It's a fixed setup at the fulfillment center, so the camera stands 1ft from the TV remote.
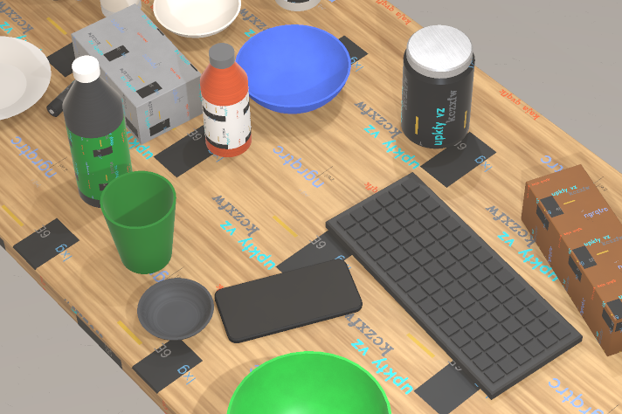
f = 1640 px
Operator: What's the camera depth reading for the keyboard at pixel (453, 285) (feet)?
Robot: 6.1
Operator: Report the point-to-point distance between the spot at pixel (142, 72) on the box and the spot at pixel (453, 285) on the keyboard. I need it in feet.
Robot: 1.5
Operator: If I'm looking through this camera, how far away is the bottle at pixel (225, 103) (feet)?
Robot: 6.3
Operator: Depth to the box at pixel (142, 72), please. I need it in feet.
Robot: 6.6
